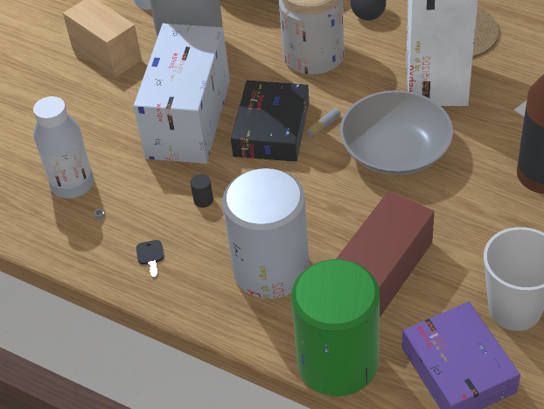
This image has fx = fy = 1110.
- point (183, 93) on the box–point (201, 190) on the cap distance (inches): 4
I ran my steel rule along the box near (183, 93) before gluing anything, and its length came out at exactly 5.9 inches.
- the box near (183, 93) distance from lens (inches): 44.3
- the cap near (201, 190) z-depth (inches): 43.6
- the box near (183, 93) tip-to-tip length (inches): 5.9
